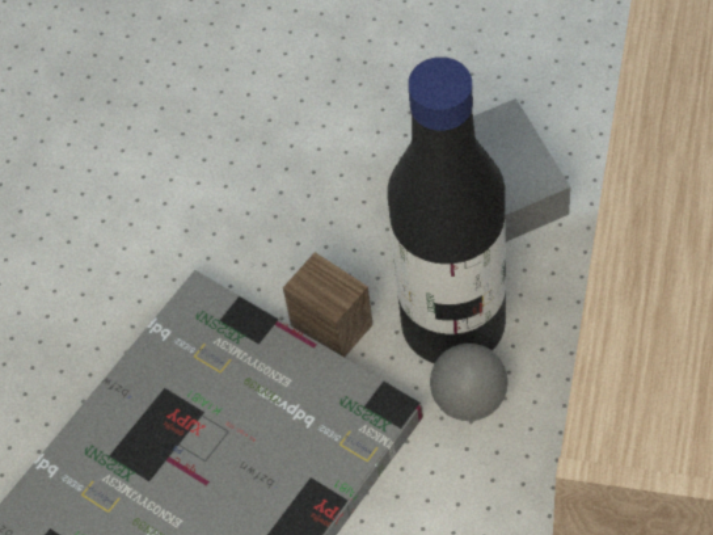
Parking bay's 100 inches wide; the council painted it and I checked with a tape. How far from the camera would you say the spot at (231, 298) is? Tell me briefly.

Around 42.6 inches.

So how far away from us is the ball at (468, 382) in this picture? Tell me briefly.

About 40.1 inches from the camera.

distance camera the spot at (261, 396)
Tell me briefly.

41.3 inches or so.

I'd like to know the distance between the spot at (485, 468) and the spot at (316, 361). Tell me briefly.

approx 4.4 inches

